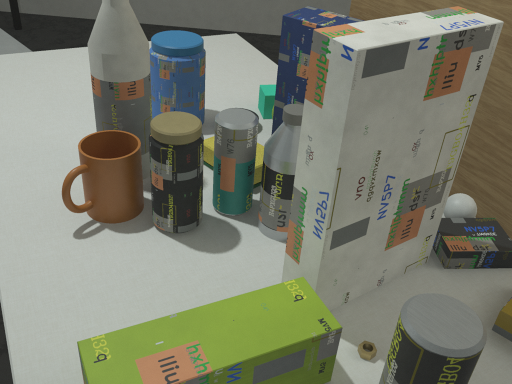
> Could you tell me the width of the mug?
9.4 centimetres
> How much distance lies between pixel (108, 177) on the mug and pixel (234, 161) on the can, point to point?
15.1 centimetres
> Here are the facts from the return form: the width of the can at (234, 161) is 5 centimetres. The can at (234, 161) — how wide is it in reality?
5 centimetres
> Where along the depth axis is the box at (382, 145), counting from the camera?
49 centimetres
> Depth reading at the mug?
64.7 centimetres
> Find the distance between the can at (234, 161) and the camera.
66.4 centimetres
